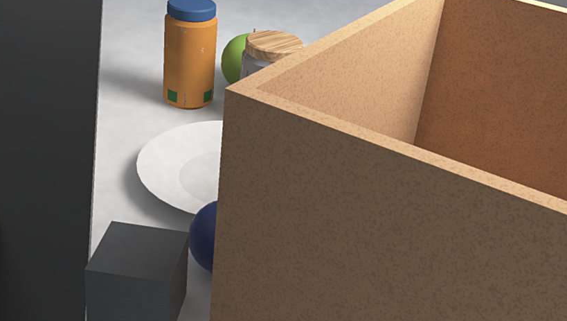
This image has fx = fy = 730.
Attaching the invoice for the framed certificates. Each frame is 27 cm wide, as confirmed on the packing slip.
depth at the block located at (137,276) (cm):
54.2
